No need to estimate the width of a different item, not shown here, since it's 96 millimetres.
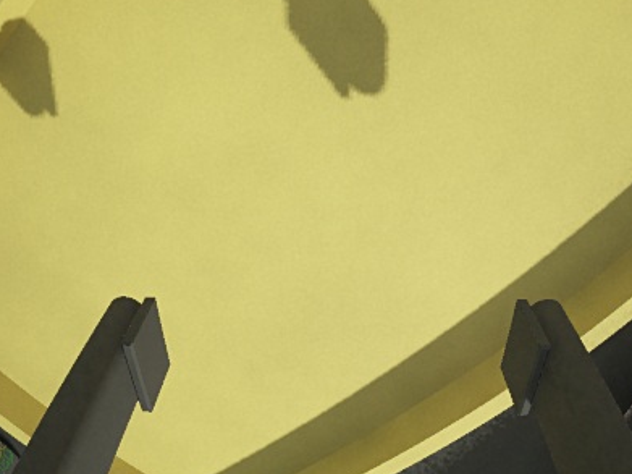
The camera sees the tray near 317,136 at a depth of 119 millimetres.
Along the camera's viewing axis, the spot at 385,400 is 160 millimetres out.
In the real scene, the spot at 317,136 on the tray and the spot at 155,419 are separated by 116 millimetres, point to point.
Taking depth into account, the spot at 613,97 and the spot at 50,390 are 202 millimetres apart.
